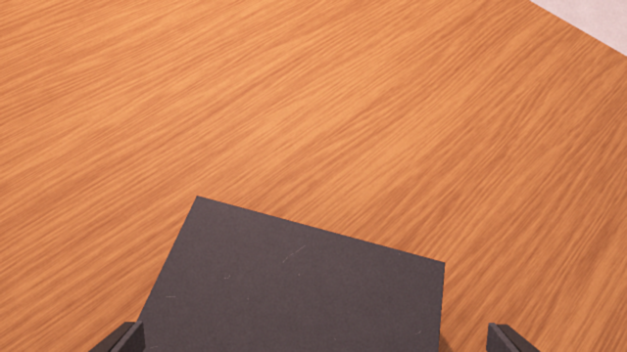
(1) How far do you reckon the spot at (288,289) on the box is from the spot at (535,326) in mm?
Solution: 227 mm or so.
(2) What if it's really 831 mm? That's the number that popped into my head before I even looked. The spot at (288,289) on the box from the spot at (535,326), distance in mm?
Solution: roughly 227 mm
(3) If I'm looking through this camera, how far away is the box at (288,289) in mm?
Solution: 222 mm, roughly.
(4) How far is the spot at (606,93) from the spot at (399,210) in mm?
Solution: ~329 mm
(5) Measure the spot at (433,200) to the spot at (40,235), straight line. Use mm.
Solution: ~371 mm
